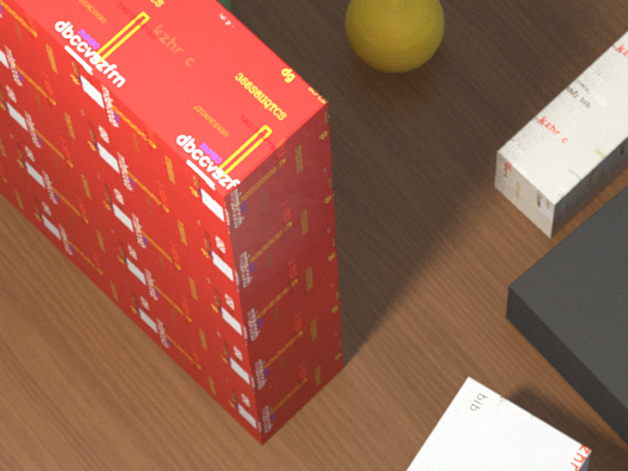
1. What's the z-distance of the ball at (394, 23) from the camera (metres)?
1.421m
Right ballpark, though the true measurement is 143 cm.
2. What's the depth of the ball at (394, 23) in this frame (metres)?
1.43m
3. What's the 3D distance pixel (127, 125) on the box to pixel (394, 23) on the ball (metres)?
0.316m
